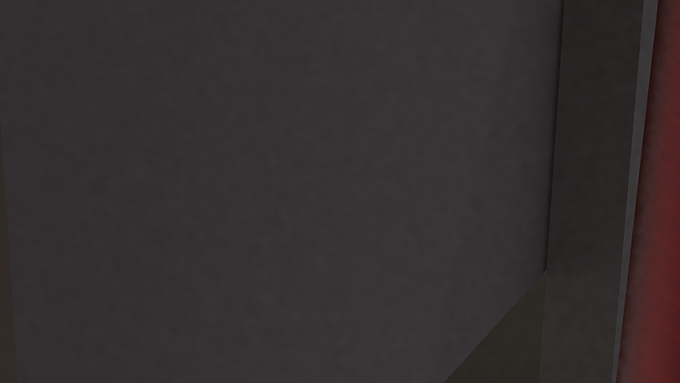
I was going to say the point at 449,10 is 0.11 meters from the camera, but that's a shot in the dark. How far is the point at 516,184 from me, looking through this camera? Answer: ~0.792 meters.
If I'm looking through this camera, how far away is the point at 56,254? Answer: ~0.563 meters.
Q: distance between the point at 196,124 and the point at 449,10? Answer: ~0.129 meters.
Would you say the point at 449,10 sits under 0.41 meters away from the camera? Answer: No.
